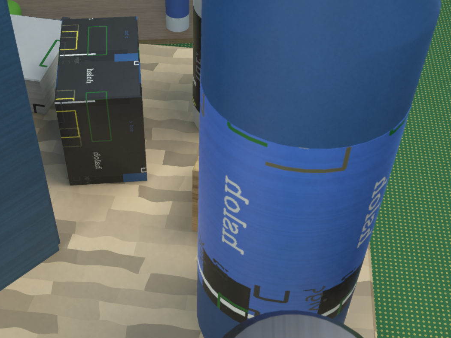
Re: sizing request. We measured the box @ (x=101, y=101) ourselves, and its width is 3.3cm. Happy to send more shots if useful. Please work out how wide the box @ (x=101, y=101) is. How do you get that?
Real span ≈ 3.3 cm (as stated)
There's nothing to calculate: the width is 3.3 cm.
